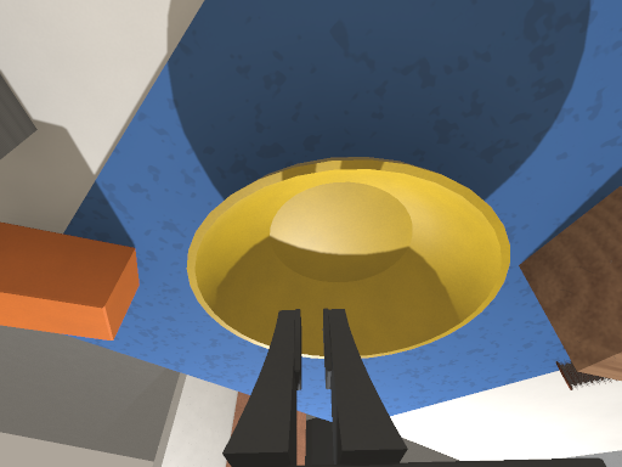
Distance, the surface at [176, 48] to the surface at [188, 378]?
around 1.855 m
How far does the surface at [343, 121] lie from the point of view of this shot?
around 0.118 m
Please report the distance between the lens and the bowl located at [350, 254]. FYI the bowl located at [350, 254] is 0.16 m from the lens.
0.16 m
